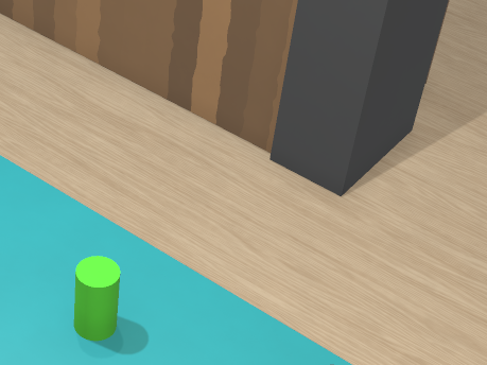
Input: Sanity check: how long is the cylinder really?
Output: Around 6.4 cm long.
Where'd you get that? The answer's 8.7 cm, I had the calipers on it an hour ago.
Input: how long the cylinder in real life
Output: I'll go with the given 8.7 cm.
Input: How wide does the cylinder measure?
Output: 4.3 cm wide.
